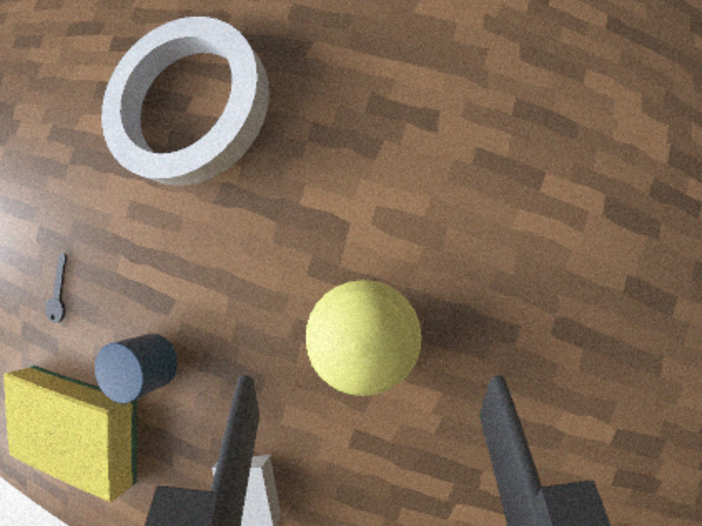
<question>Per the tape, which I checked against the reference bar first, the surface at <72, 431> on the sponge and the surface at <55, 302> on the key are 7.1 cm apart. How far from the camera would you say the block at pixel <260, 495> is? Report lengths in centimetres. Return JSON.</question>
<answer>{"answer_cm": 17.6}</answer>
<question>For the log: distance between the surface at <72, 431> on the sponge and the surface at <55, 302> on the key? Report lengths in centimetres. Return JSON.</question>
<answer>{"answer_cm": 7.1}</answer>
